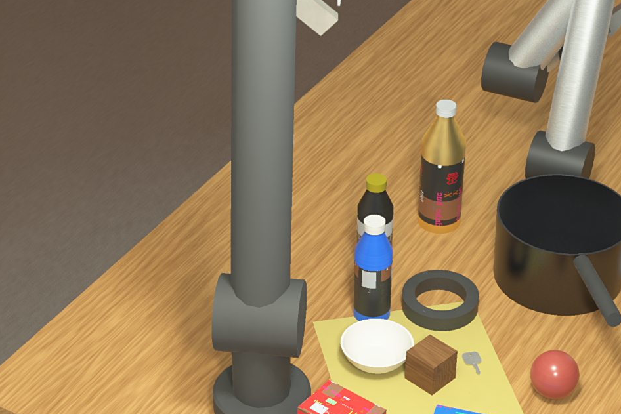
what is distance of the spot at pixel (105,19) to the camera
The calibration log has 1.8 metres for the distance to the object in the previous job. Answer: 4.8 metres
